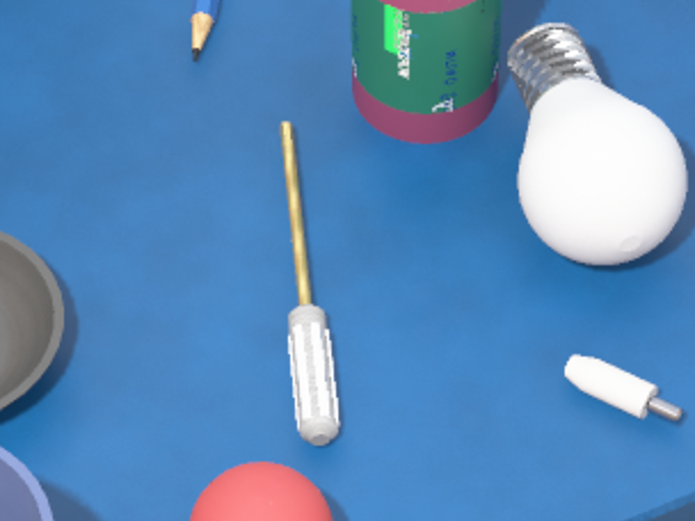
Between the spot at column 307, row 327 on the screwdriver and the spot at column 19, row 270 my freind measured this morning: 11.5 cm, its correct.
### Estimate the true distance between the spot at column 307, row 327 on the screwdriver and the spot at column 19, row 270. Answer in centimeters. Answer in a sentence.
The spot at column 307, row 327 on the screwdriver and the spot at column 19, row 270 are 11.5cm apart.

